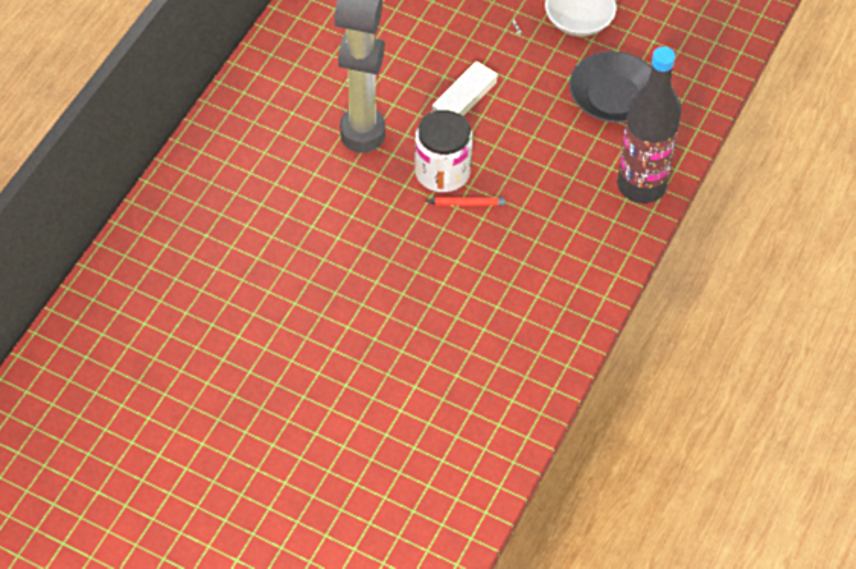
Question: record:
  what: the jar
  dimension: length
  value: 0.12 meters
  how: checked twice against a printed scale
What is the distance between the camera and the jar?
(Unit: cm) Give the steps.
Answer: Real size = 12.0 cm (as stated)
Edges: (443, 110), (443, 190)
Size in the image = 190 - 110 = 80 px
Focal length ≈ 2070 px
Depth = focal length × real size / size in the image = 2070 × 12.0 / 80 = 310.5 cm
